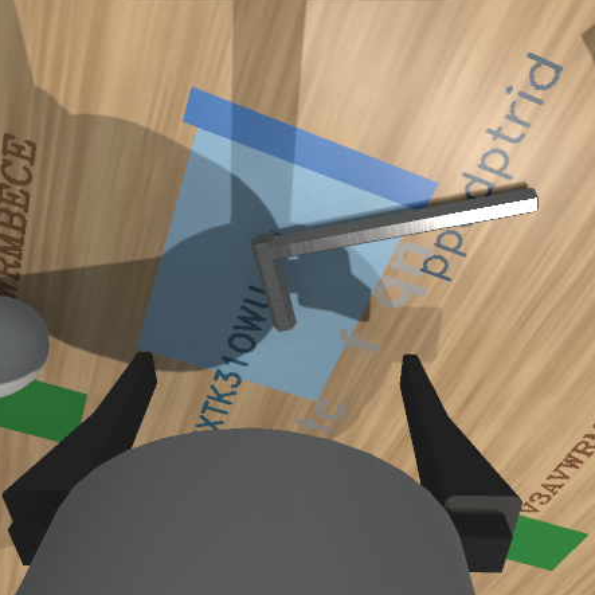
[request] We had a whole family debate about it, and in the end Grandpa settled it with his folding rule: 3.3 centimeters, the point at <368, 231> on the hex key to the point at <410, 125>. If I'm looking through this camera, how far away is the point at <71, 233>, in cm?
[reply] 16.3 centimeters
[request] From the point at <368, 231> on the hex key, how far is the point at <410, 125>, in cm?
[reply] 3.3 centimeters
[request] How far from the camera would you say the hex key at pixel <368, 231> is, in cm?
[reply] 15.3 centimeters
